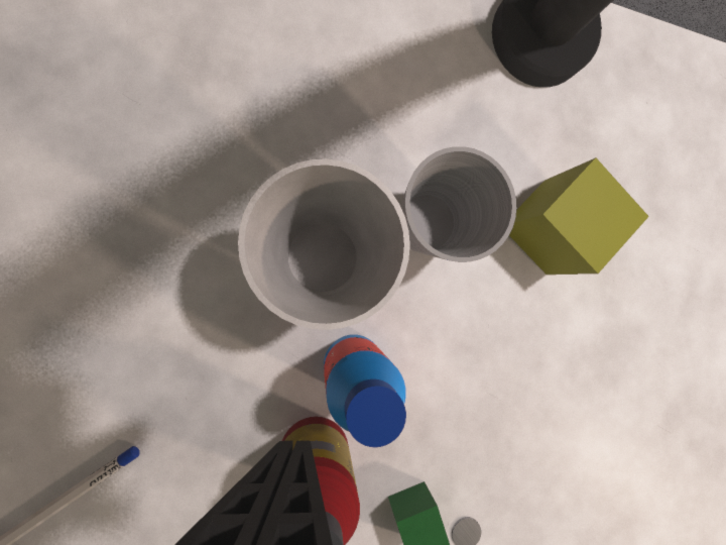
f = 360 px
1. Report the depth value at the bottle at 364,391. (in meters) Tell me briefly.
The scene depth at the bottle at 364,391 is 0.179 m.
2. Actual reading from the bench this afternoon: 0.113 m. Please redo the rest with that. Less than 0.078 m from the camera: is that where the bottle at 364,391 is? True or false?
false
